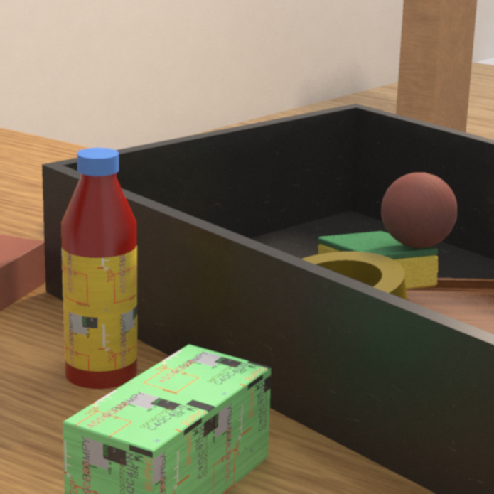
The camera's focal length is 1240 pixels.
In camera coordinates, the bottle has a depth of 91.5 cm.
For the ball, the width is 6.5 cm.
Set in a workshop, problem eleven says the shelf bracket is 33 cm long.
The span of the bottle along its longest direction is 18.3 cm.
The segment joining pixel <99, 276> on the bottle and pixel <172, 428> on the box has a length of 20.2 cm.
